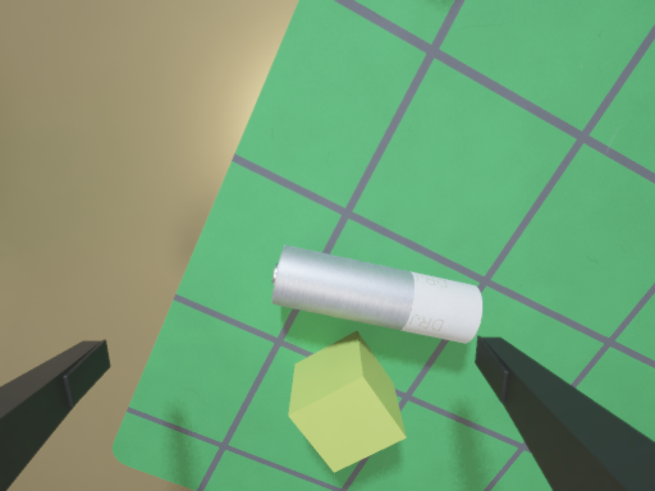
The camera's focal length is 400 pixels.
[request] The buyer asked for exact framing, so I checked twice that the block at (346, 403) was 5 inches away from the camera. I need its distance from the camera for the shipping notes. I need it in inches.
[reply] 5 inches
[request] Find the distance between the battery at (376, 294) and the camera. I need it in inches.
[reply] 5 inches
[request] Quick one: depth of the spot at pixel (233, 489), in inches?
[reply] 7 inches
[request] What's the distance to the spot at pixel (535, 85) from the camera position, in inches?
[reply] 5 inches
